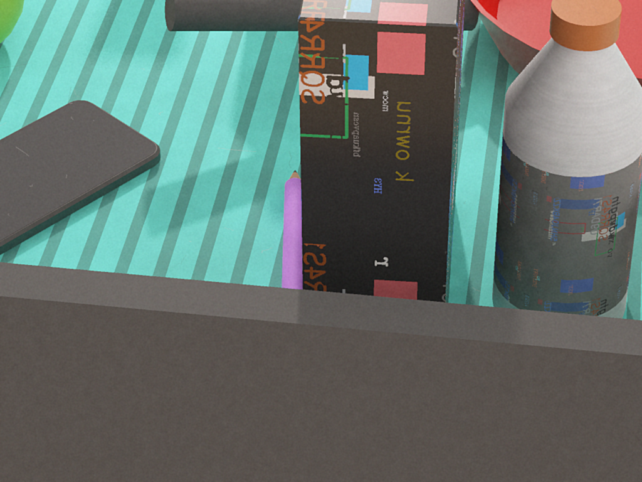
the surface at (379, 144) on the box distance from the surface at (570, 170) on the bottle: 0.12 m
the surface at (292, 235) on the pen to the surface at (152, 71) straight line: 0.18 m
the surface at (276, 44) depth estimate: 1.1 m
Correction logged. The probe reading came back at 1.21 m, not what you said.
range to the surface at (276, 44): 1.21 m
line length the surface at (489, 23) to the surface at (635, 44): 0.11 m
